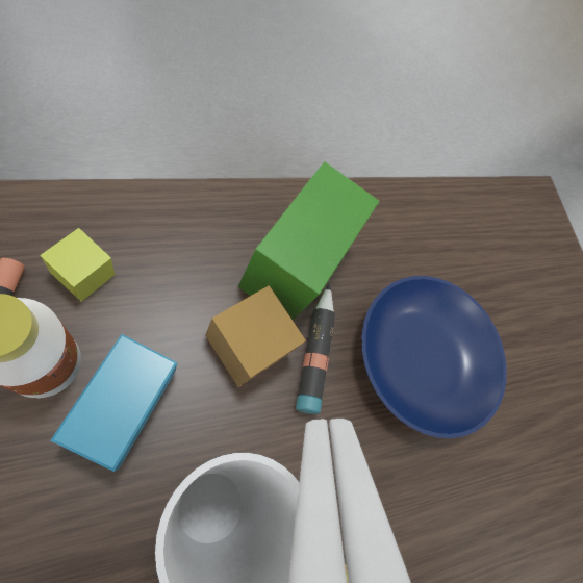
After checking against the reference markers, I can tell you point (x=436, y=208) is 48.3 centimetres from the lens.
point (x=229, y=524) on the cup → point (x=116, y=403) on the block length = 12.3 centimetres.
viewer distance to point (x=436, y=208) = 48.3 centimetres.
